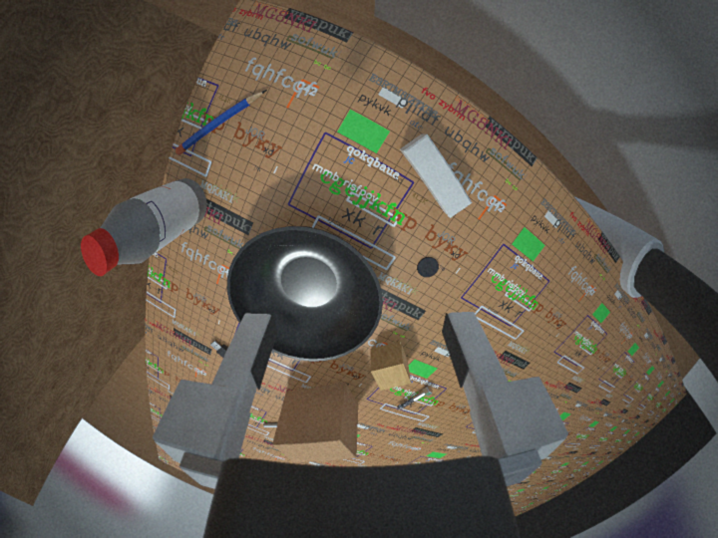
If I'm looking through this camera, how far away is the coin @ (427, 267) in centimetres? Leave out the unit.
26.6
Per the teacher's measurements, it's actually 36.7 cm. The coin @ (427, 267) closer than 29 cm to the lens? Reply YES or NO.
NO
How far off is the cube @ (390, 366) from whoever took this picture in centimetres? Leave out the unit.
39.1
